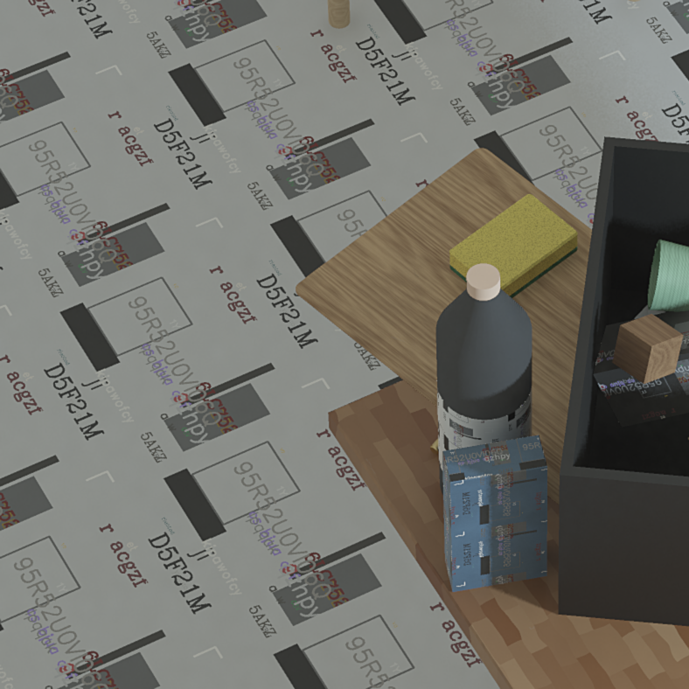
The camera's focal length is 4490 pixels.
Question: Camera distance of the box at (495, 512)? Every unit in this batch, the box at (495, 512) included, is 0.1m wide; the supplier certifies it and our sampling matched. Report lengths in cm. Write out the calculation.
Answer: Real size: about 10.0 cm (as stated)
Endpoints: (444, 514), (547, 512)
Size in pixels = sqrt((547 - 444)^2 + (514 - 512)^2) = 103 px
Distance = focal length * real size / size in pixels = 4490 * 10.0 / 103 = 435.9 cm
